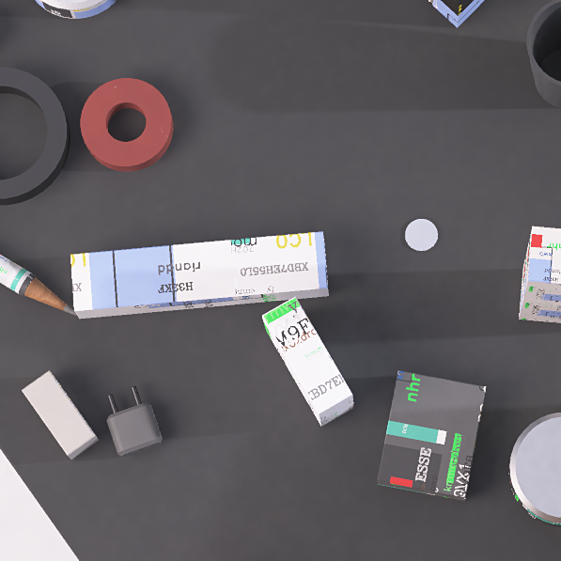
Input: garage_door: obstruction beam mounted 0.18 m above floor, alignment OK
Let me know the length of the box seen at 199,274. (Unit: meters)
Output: Roughly 0.19 m at its longest.
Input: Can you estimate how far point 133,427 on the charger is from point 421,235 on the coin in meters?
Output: Roughly 0.27 m.
